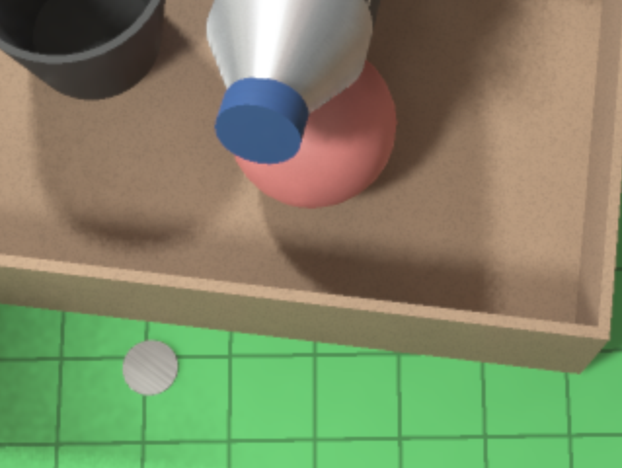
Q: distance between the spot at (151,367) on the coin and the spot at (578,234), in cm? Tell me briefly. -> Close to 18.2 centimetres.
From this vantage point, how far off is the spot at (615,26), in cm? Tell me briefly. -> Roughly 59.2 centimetres.
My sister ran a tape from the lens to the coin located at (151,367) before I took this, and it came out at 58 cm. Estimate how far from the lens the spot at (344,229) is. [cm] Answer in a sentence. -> That's 59 centimetres.
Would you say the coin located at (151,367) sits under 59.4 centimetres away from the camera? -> yep
